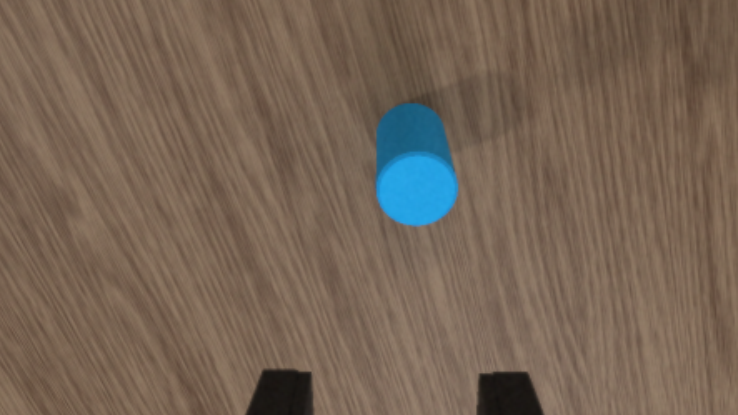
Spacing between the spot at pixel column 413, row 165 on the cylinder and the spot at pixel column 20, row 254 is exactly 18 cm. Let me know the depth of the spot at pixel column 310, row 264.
The camera is 30.3 cm from the spot at pixel column 310, row 264.
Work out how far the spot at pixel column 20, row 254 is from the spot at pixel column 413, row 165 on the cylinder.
18 cm
